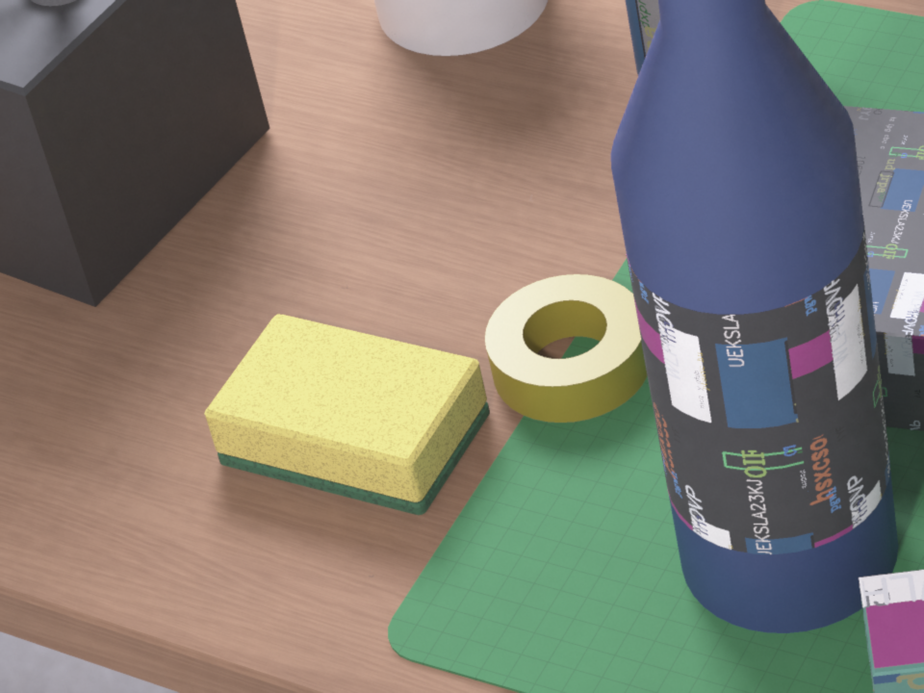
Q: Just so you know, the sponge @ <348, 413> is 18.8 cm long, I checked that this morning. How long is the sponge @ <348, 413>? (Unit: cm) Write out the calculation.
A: Actual span = 18.8 cm (given)
Answer: 18.8 cm
